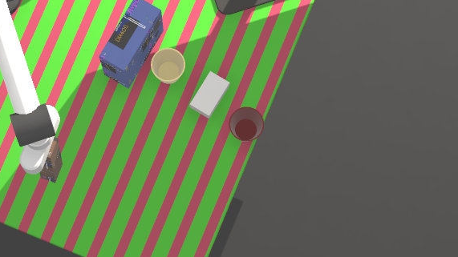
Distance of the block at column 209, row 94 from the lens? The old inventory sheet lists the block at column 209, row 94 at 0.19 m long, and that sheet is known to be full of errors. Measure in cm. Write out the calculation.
Real size ≈ 9.8 cm
Endpoints: (198, 112), (220, 77)
Size in pixels = √((220 − 198)² + (112 − 77)²) = 41 px
Focal length ≈ 1890 px
Depth = focal length × real size ÷ size in pixels = 1890 × 9.8 ÷ 41 = 451.8 cm
